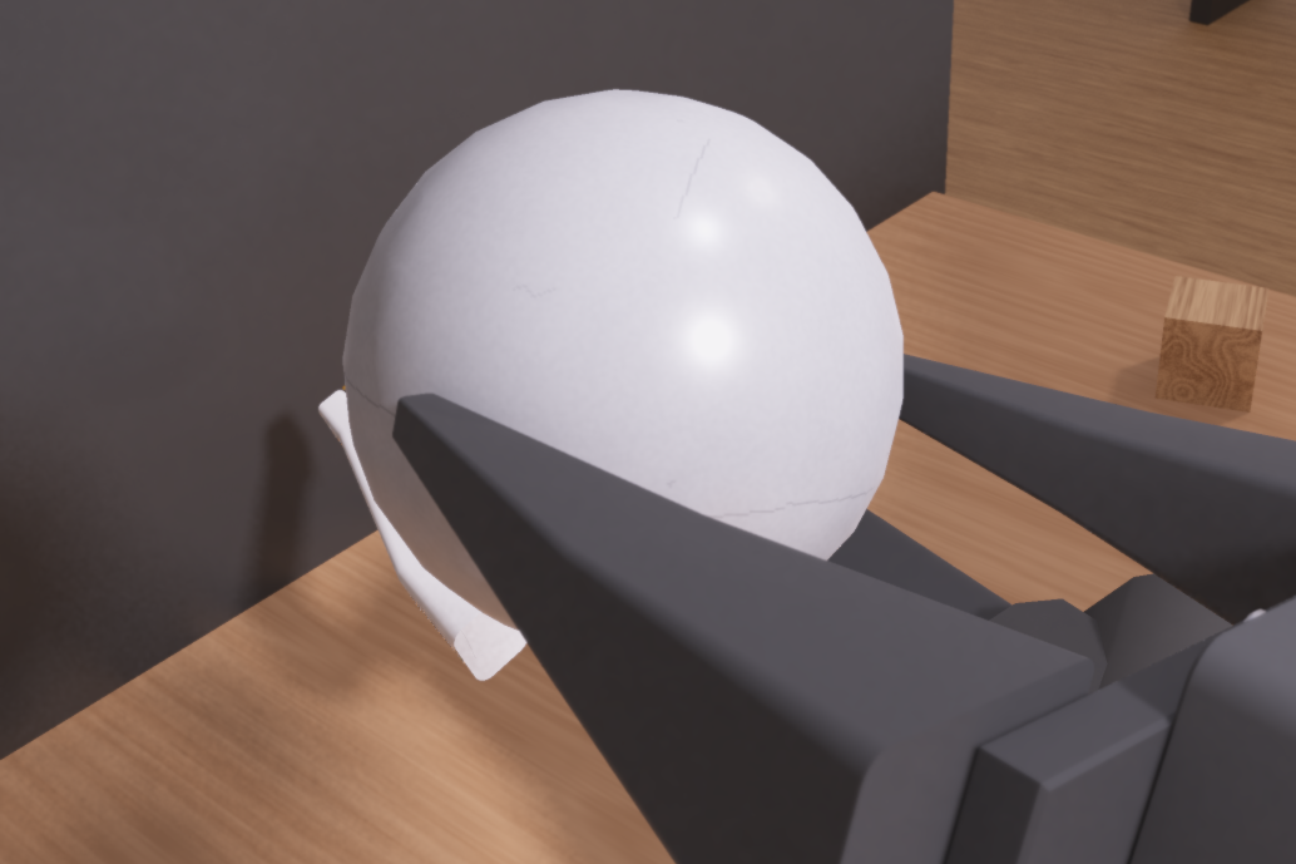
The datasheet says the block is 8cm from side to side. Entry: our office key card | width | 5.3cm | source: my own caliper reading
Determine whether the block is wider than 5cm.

Yep

